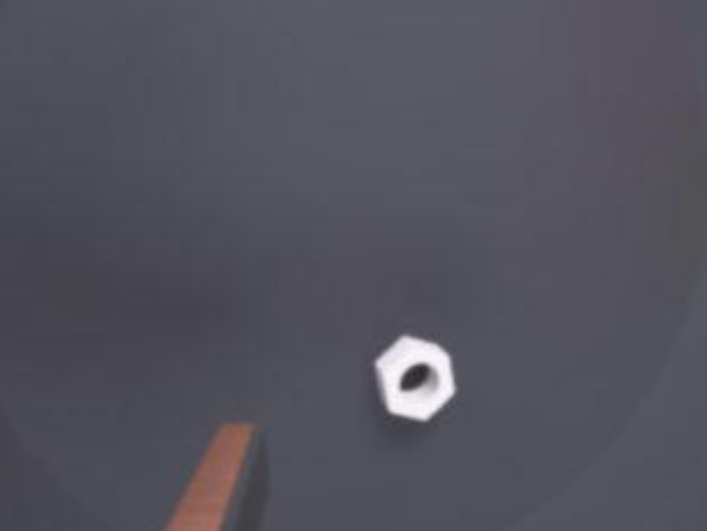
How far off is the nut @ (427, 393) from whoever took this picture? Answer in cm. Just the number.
17
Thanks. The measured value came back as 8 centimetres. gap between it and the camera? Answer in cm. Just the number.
8
